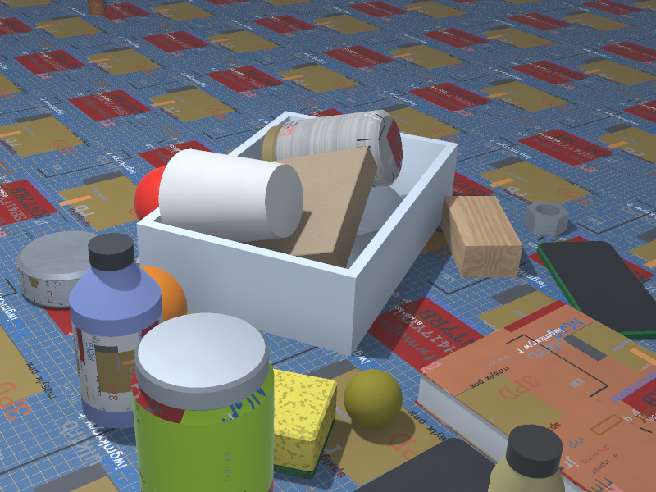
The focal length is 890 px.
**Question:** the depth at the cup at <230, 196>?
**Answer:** Its depth is about 727 mm.

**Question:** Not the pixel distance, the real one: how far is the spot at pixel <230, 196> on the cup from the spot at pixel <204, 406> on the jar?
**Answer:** The distance is about 301 mm.

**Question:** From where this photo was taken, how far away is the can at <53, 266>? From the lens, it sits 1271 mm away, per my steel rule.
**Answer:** 1271 mm from the camera.

